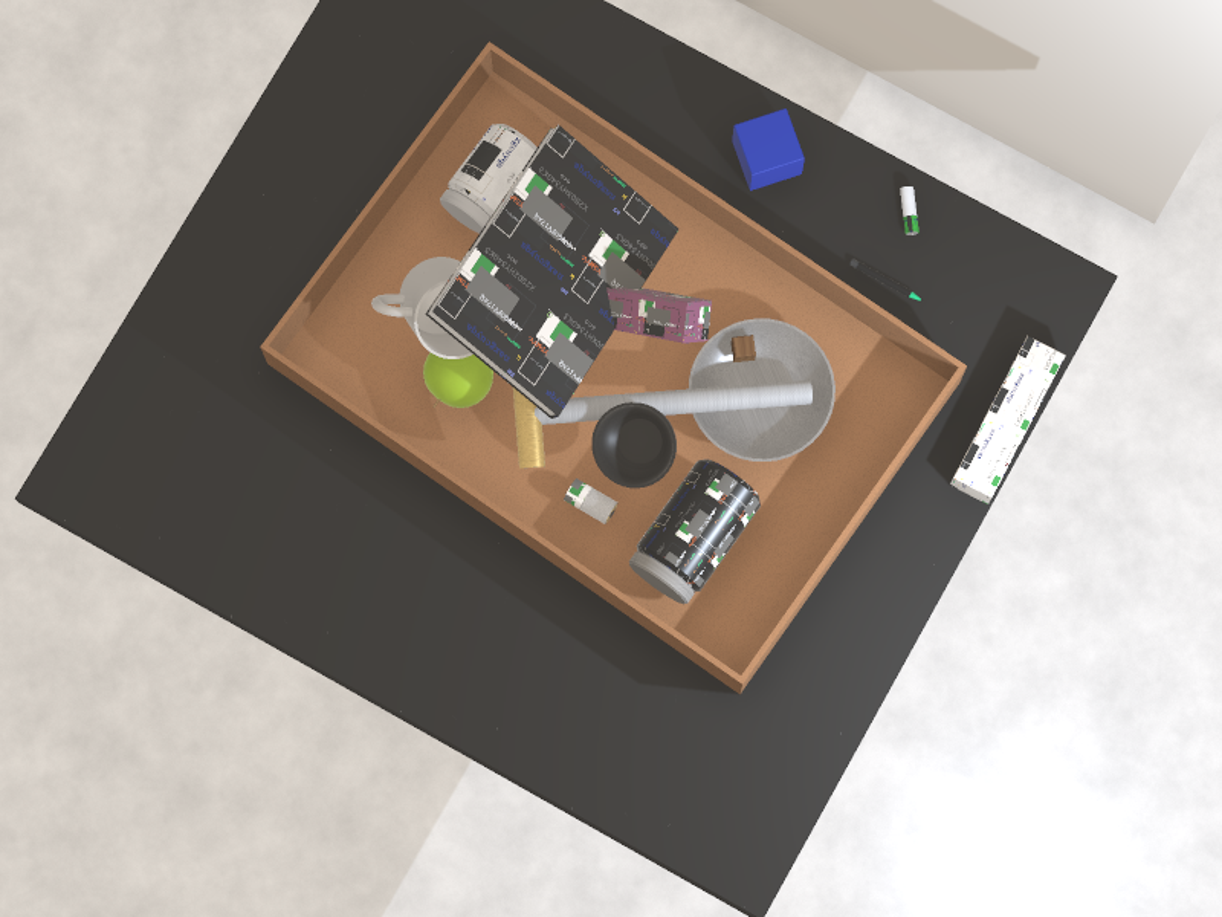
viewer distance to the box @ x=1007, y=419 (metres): 3.42
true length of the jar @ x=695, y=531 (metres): 0.14
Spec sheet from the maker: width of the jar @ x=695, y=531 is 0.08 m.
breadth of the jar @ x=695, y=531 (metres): 0.08
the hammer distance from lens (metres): 3.45
